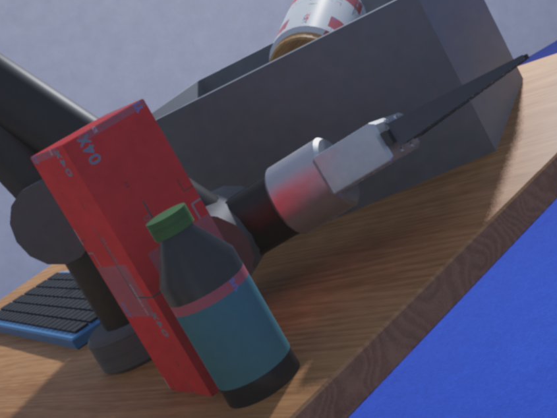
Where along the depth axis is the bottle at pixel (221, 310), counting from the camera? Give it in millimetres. 701 millimetres.
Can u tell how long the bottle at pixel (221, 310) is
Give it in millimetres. 143 millimetres.
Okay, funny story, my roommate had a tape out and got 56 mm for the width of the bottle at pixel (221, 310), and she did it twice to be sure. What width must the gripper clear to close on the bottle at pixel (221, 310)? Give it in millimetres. 56 millimetres.
